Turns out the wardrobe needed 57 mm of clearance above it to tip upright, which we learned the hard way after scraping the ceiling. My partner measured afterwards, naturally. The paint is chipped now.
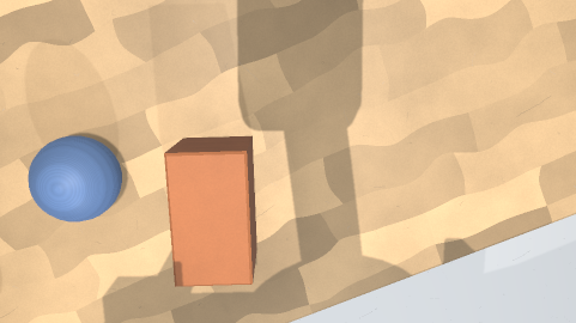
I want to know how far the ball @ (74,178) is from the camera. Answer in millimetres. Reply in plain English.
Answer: About 226 millimeters from the camera.
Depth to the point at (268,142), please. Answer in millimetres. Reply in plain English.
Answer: 265 millimeters or so.
